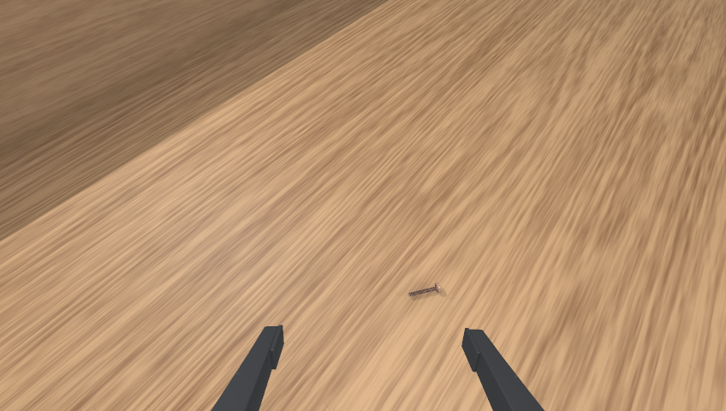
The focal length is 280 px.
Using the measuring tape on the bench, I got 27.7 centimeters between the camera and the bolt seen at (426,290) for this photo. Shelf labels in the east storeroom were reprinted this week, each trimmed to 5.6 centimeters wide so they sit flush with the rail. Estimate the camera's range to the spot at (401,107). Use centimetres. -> Around 44.8 centimeters
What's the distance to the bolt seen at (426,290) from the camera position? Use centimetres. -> 27.7 centimeters
